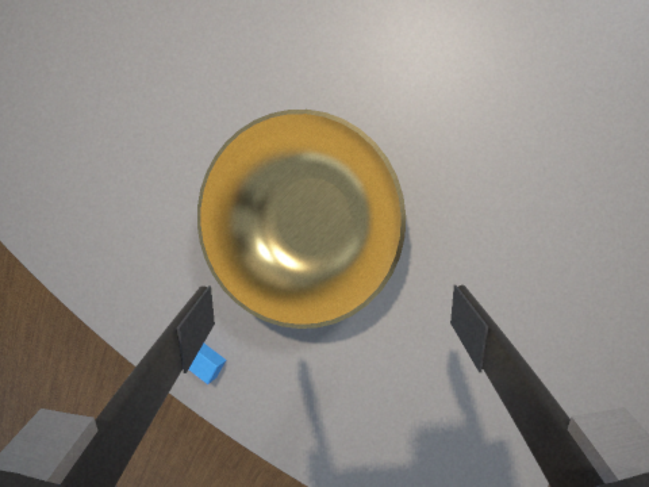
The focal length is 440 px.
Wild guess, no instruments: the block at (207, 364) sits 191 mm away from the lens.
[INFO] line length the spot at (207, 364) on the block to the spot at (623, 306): 320 mm
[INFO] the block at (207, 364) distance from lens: 335 mm
